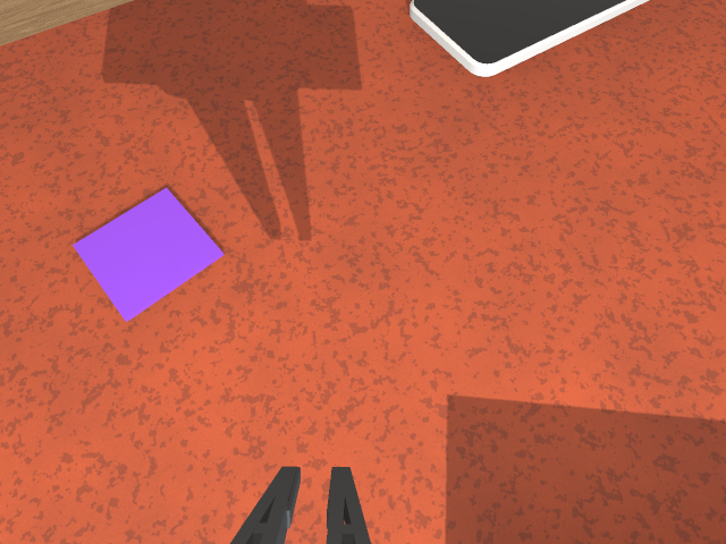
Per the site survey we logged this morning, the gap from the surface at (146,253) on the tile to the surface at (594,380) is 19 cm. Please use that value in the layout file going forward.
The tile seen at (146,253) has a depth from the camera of 20.7 cm.
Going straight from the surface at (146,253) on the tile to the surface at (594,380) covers 19 cm.
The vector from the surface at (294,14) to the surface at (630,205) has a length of 21.8 cm.
